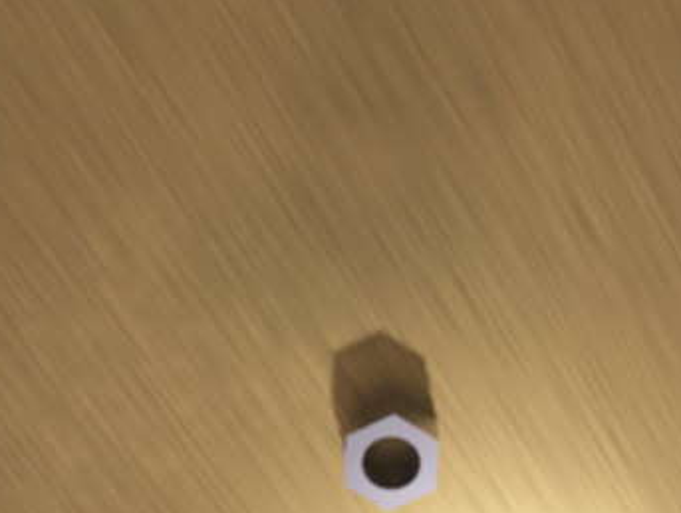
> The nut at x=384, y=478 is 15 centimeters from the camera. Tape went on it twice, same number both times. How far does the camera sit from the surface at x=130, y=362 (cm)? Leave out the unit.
15.3
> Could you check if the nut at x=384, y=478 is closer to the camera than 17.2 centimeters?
Yes
